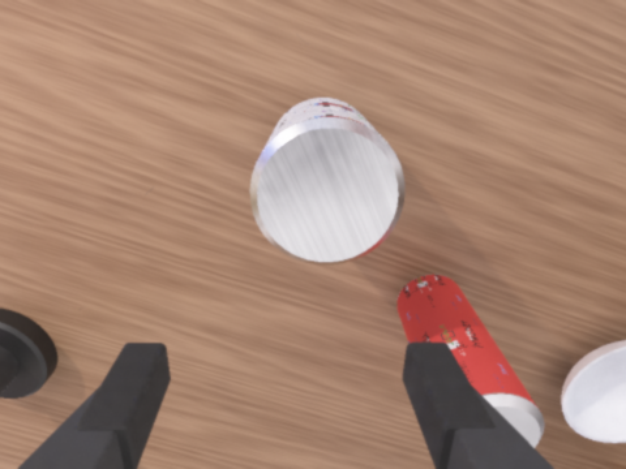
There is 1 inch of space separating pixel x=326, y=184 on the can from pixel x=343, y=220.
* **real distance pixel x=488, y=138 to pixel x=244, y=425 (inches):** 17
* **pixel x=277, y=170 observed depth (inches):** 9.2
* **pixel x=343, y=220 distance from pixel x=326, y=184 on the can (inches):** 1
